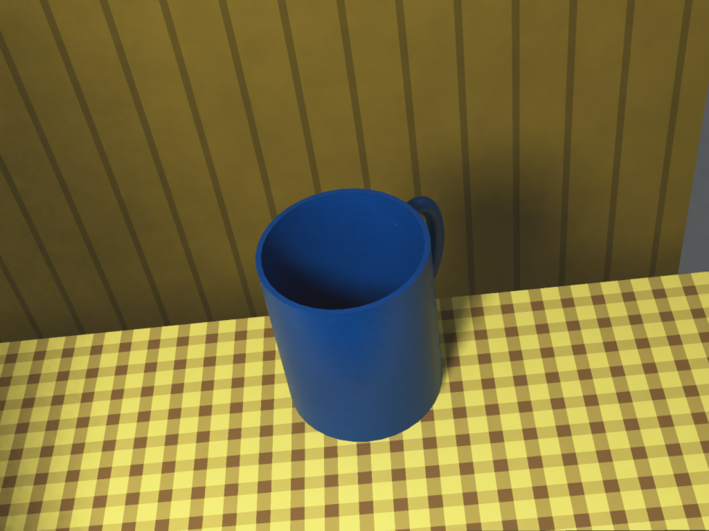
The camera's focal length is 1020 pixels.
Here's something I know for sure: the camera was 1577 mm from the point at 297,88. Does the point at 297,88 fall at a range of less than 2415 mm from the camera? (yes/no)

yes

